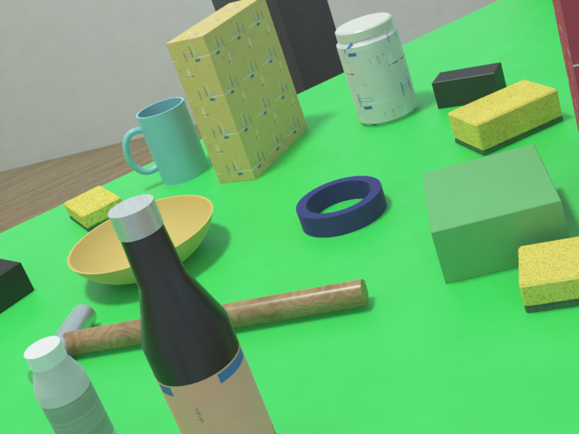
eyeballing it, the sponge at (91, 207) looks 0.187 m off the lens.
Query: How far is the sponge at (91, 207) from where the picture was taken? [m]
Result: 1.215
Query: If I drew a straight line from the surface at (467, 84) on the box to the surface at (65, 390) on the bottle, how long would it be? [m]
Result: 0.703
